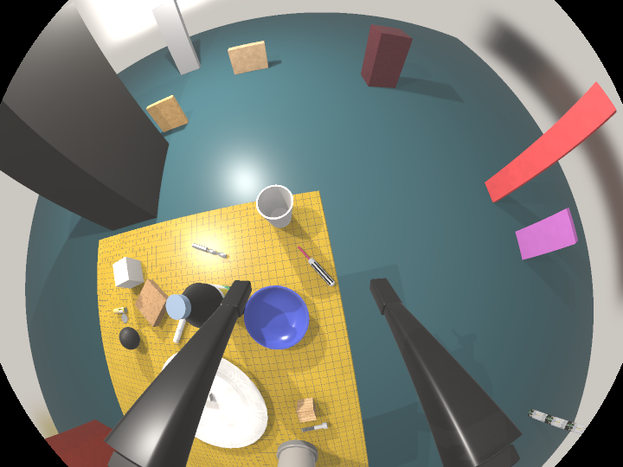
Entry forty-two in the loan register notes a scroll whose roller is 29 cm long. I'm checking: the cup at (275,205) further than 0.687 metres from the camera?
No

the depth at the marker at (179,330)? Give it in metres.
Around 0.347 metres

